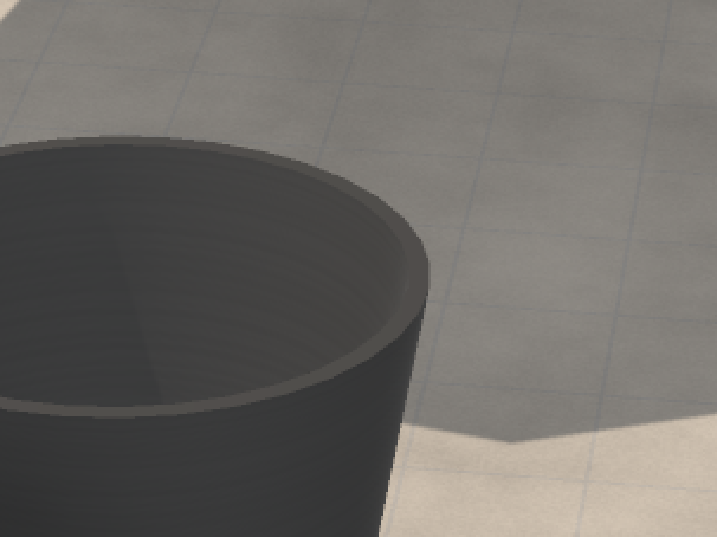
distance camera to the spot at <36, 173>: 67cm.
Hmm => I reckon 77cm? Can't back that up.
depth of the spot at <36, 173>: 67cm.
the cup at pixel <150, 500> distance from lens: 61cm.
